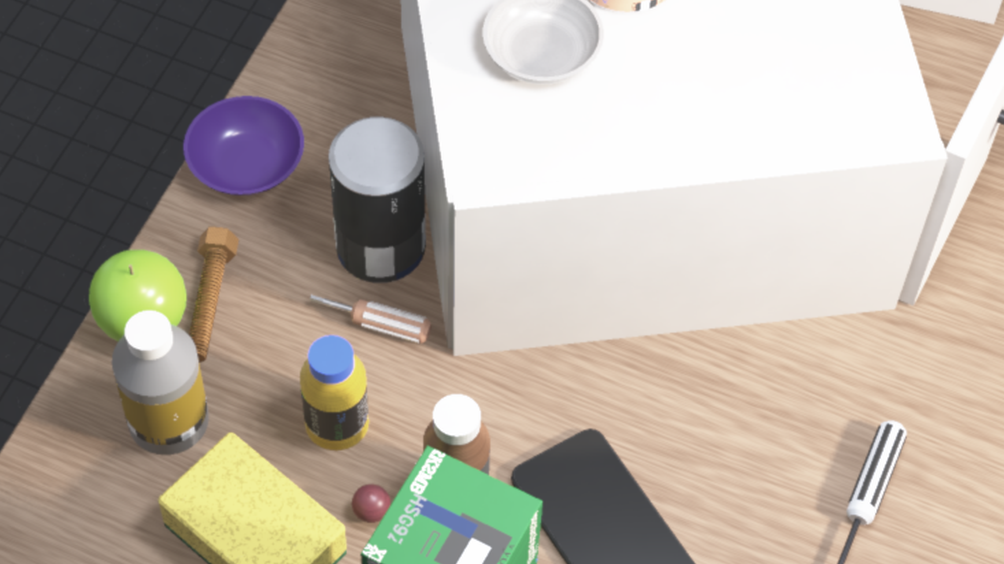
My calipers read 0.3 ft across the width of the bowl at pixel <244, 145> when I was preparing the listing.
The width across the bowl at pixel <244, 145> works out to 0.3 ft.
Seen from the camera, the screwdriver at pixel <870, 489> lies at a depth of 4.9 ft.
